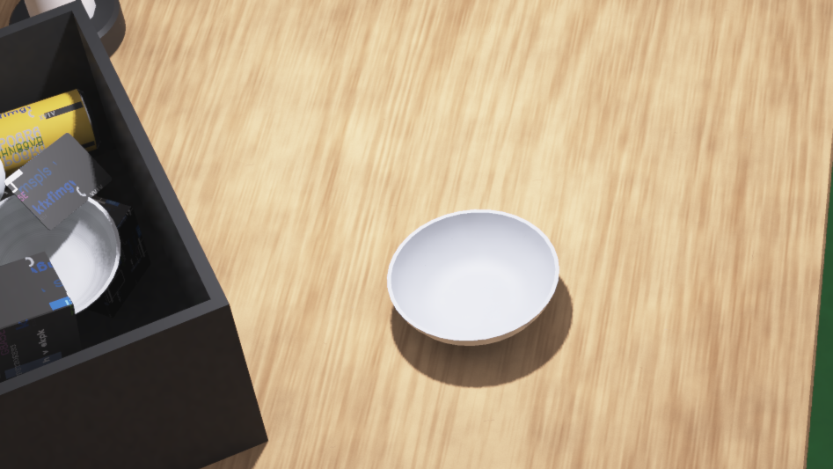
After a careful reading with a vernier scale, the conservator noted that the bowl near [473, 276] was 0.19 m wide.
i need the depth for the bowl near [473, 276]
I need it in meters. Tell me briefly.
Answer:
Depth: 2.31 m.
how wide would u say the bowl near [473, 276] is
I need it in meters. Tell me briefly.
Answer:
0.19 m, going by the figure you gave.
